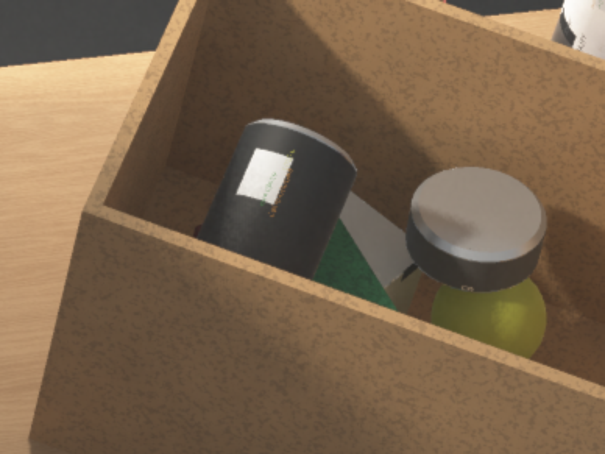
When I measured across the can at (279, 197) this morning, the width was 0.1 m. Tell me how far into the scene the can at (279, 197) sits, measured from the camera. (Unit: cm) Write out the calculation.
True span = 10.0 cm (as stated)
Endpoints: (224, 172), (337, 220)
Apparent span = sqrt((337 - 224)^2 + (220 - 172)^2) = 123 px
Focal length ≈ 3520 px
Depth = focal length * true span / apparent span = 3520 * 10.0 / 123 = 286.2 cm
